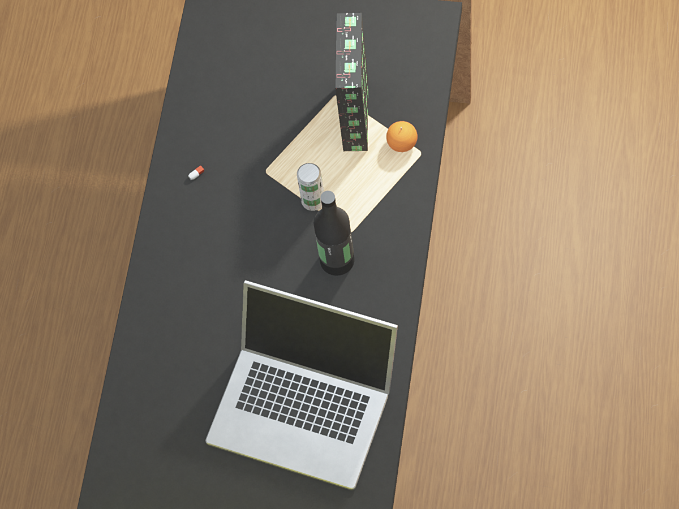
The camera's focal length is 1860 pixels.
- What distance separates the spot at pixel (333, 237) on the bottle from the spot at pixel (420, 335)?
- 2.7 feet.
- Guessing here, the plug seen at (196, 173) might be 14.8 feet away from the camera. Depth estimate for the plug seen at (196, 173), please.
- 13.7 feet.
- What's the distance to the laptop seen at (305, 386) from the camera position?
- 12.9 feet.
